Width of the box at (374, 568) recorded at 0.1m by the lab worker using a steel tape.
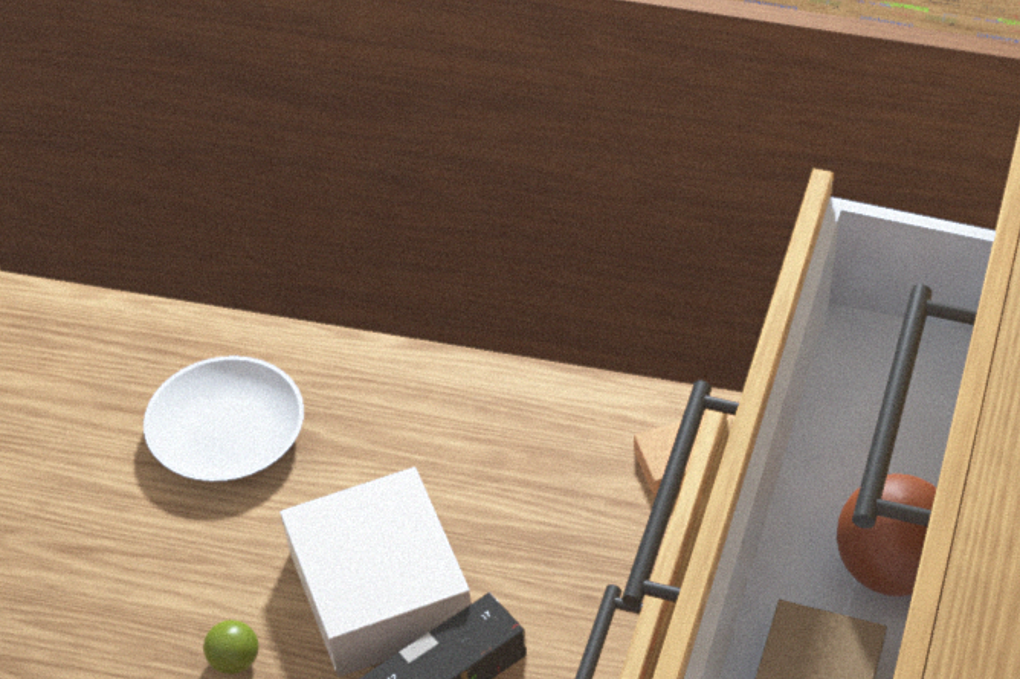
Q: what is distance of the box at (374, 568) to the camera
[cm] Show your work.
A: True span = 10.0 cm (as stated)
Endpoints: (308, 595), (448, 542)
Span in pixels = √((448 - 308)² + (595 - 542)²) = 150 px
Focal length ≈ 1960 px
Distance from the camera = focal length · true span / span in pixels = 1960 · 10.0 / 150 = 130.7 cm
